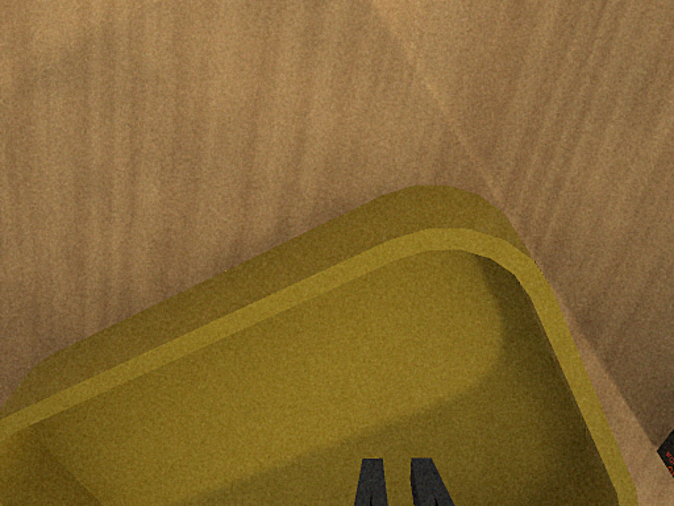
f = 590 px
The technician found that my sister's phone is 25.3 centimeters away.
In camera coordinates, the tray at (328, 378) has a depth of 17 centimeters.
